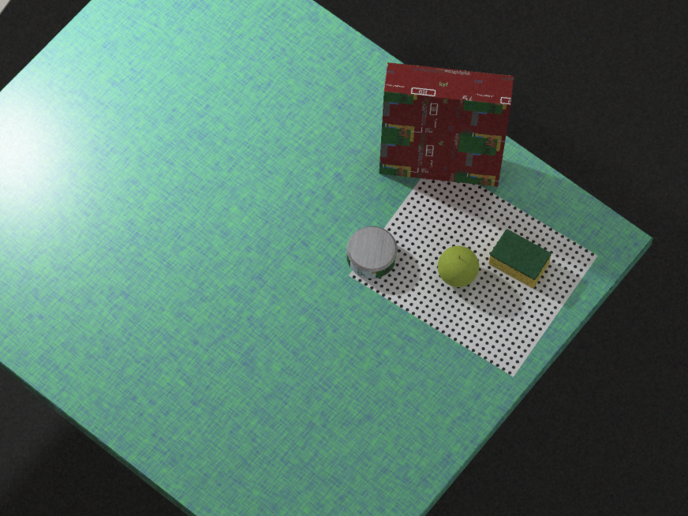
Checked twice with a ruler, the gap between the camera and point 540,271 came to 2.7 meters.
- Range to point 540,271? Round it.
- 2.7 meters
